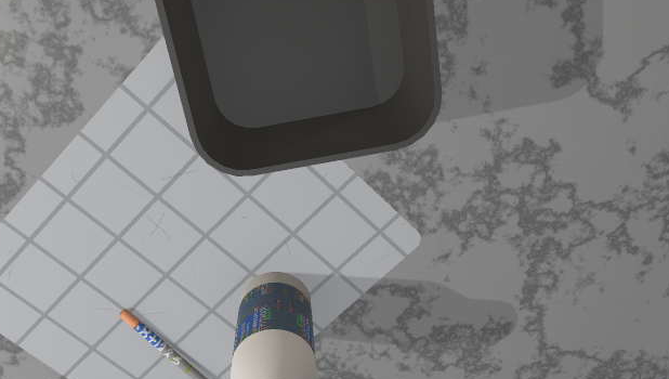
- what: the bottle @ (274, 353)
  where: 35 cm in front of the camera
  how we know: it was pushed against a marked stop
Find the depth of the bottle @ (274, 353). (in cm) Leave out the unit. 35
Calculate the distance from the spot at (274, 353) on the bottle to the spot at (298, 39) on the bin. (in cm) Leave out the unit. 19.5
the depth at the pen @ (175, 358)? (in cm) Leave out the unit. 44.7
